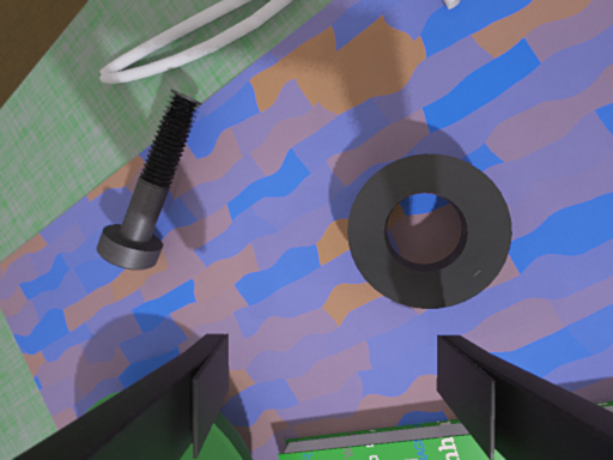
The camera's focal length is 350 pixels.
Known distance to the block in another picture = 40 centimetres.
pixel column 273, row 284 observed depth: 18 centimetres
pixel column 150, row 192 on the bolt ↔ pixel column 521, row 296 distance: 18 centimetres
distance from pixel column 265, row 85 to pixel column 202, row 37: 5 centimetres
